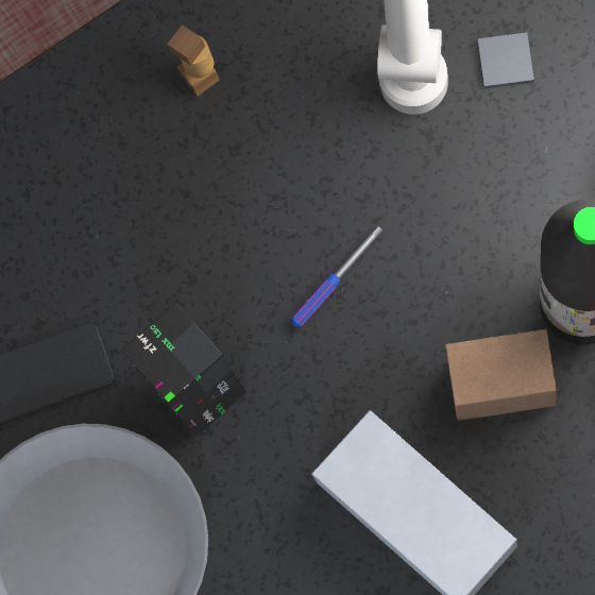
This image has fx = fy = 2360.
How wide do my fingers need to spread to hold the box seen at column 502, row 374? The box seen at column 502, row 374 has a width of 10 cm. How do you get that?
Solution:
Real span = 10.0 cm (given)
So the width is 10.0 cm.
